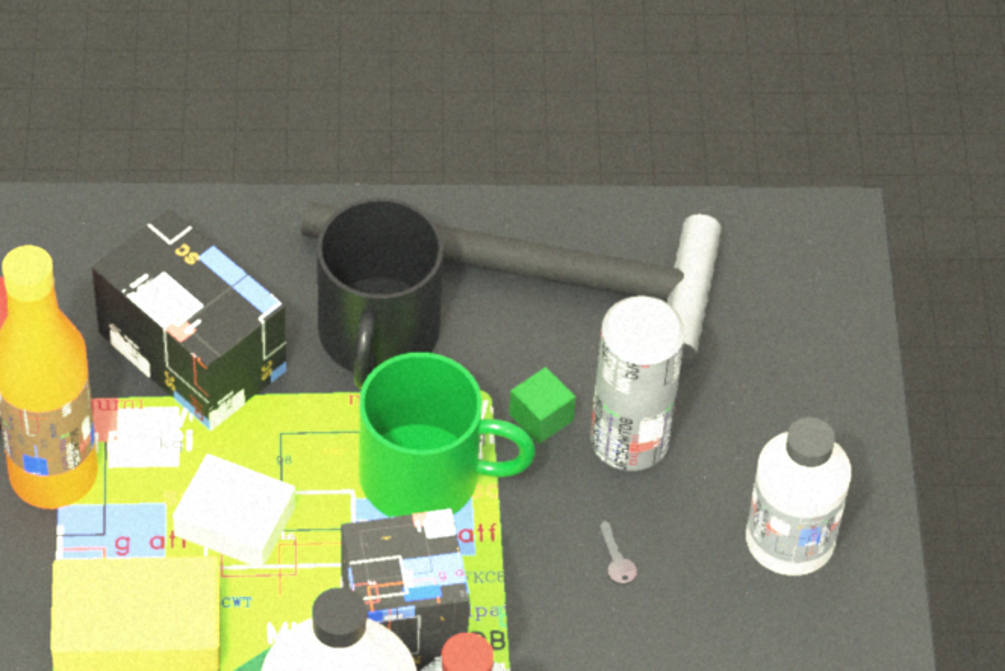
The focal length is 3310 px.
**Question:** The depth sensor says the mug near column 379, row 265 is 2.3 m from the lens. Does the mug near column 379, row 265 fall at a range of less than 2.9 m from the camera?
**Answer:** yes

